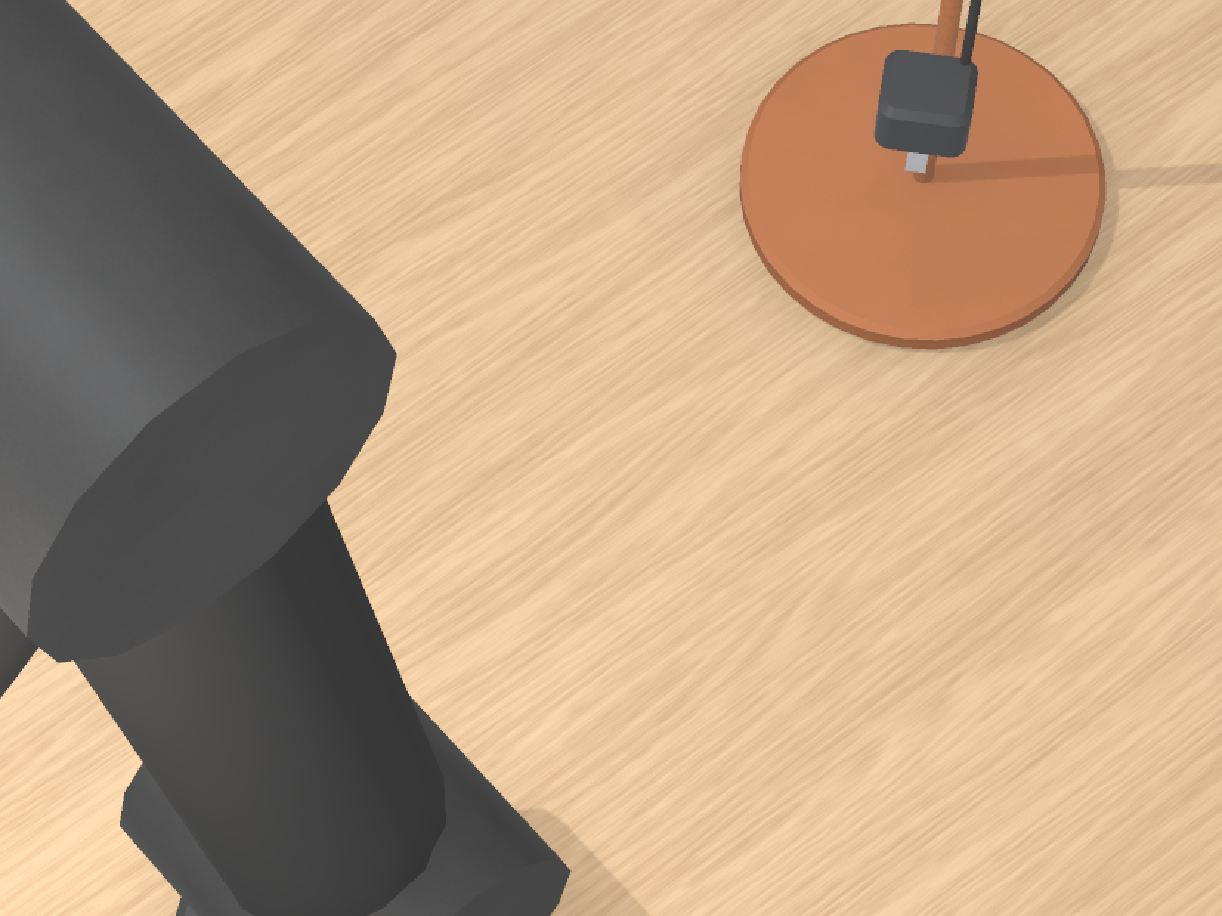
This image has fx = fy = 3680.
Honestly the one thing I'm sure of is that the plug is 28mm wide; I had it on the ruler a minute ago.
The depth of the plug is 1093mm.
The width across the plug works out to 28mm.
